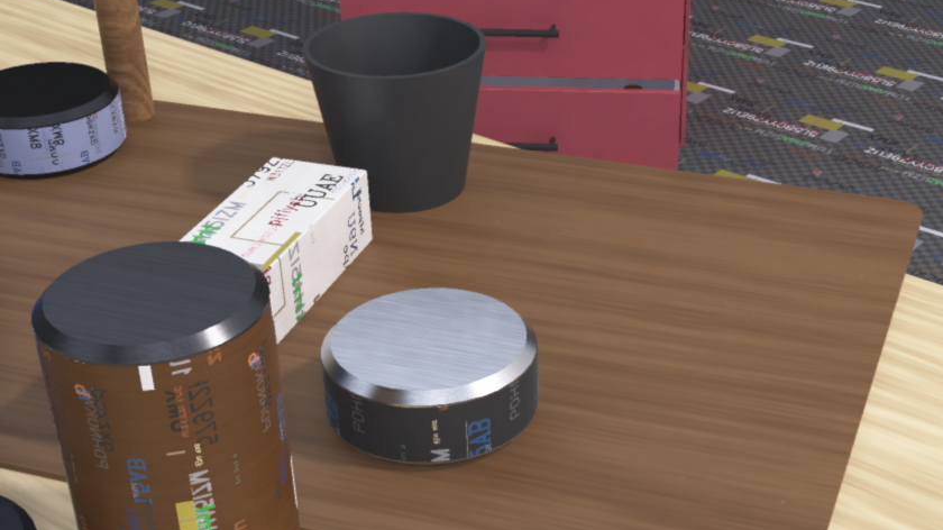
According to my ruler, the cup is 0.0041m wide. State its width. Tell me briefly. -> I think there's been a mix-up: it looks like 0.075m, not 0.0041m.
